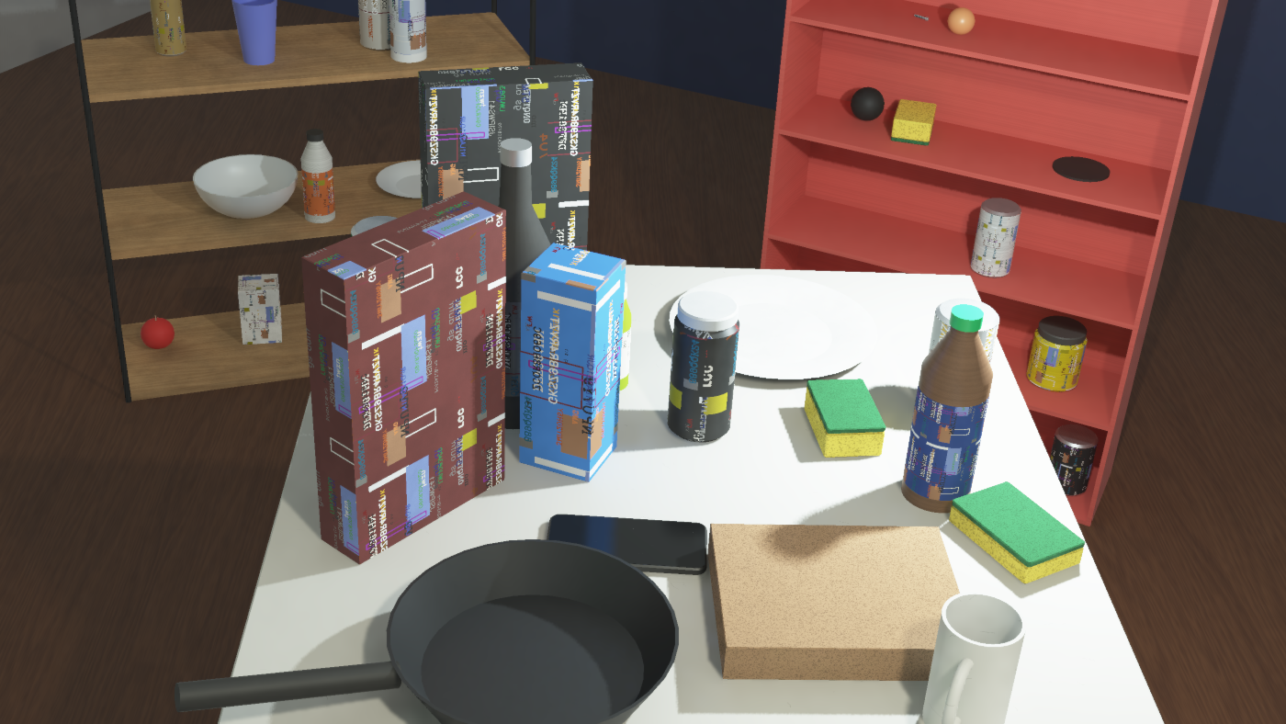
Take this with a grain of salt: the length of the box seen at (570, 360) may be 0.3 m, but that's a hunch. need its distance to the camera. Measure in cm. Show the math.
True size ≈ 22.7 cm
Opposite edges: (563, 474), (574, 248)
Size in pixels = sqrt((574 - 563)^2 + (474 - 248)^2) = 226 px
Focal length ≈ 1580 px
Distance from the camera = focal length * true size / size in pixels = 1580 * 22.7 / 226 = 158.7 cm
